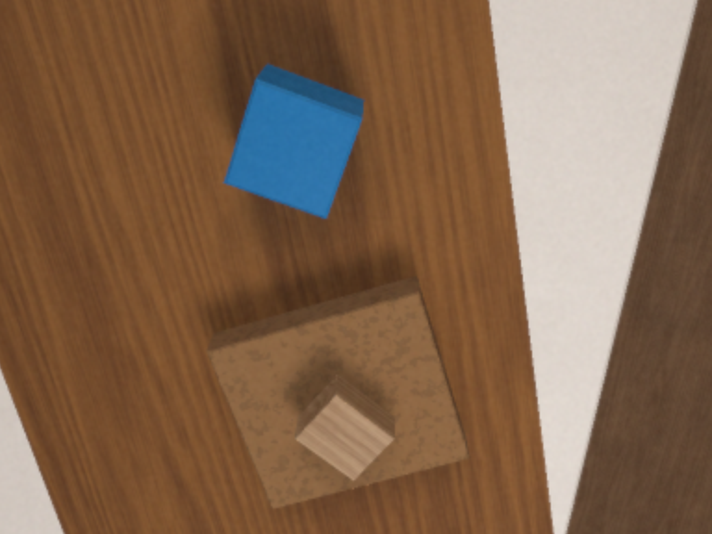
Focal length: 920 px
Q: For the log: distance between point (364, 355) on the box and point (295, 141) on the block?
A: Measured in 3D, the distance from point (364, 355) on the box to point (295, 141) on the block is 10.2 centimeters.
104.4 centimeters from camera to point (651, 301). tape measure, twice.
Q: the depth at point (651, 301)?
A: The z-distance from the camera to point (651, 301) is 104.4 centimeters.
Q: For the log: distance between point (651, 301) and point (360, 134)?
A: Going straight from point (651, 301) to point (360, 134) covers 76.1 centimeters.
